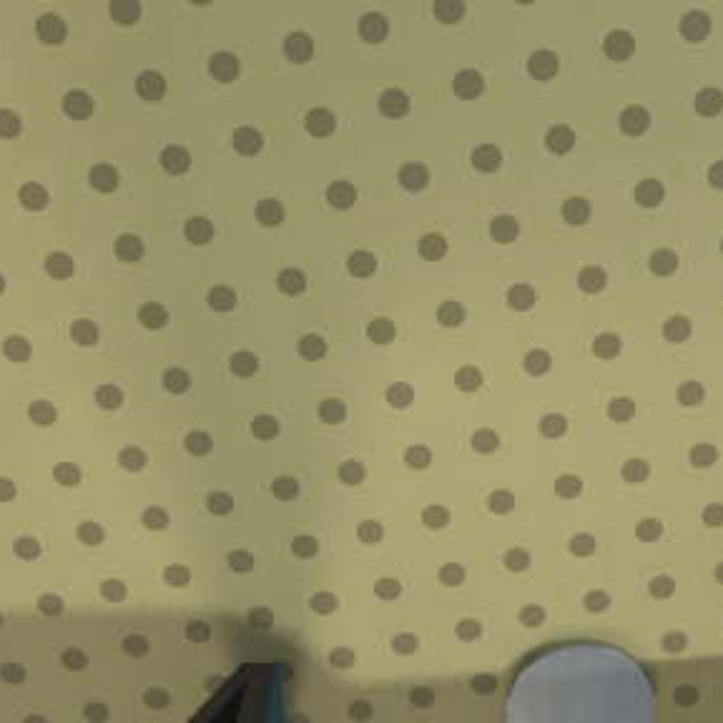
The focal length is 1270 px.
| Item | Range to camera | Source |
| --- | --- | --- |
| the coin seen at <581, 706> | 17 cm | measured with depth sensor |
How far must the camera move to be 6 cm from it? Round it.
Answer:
That comes to 11 cm.
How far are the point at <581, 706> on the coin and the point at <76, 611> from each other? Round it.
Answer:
Straight line: 7 cm.
